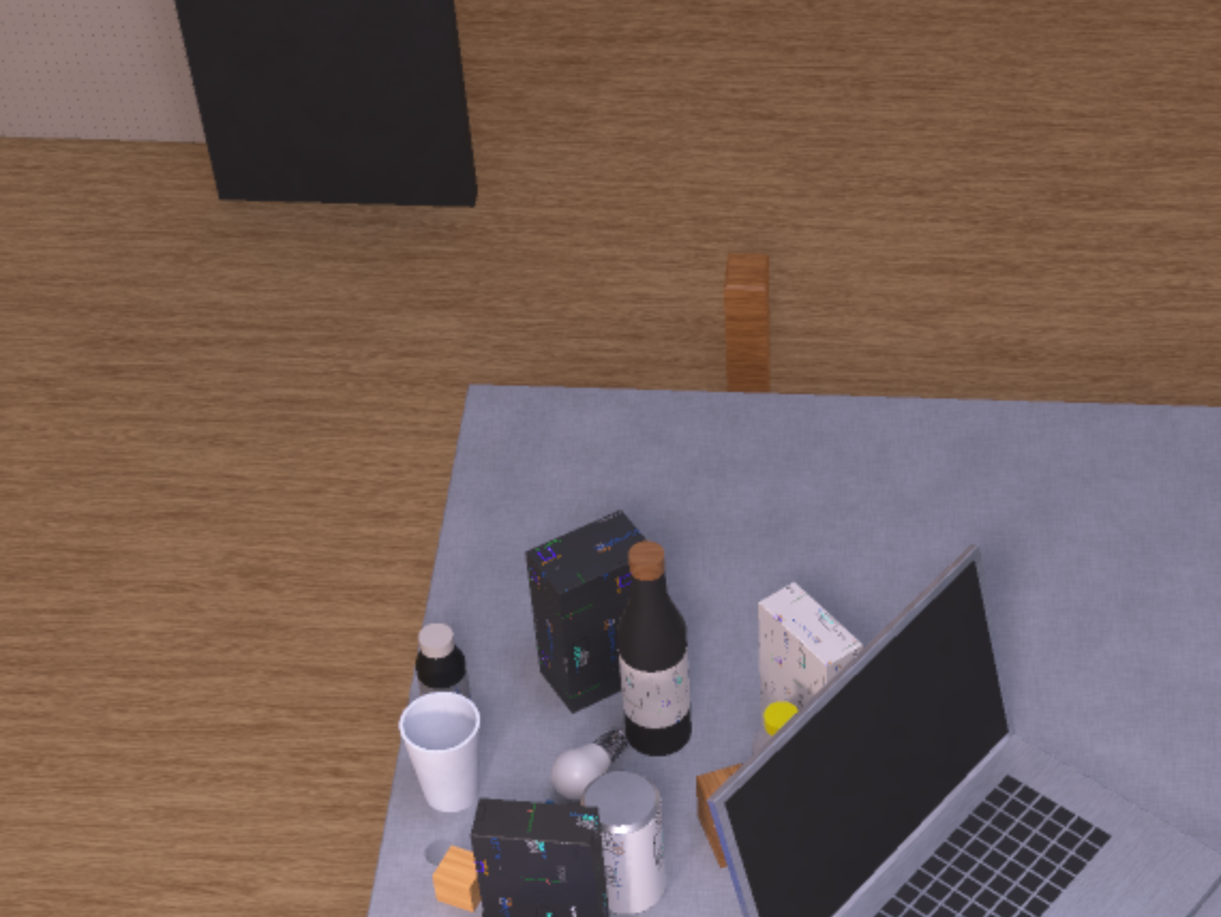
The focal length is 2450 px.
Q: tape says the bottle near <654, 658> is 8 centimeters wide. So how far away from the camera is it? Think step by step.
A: True size = 8.0 cm (your figure)
Opposite edges: (620, 651), (686, 647)
Size in pixels = sqrt((686 - 620)^2 + (651 - 647)^2) = 66 px
Depth = focal length * true size / size in pixels = 2450 * 8.0 / 66 = 297.0 cm
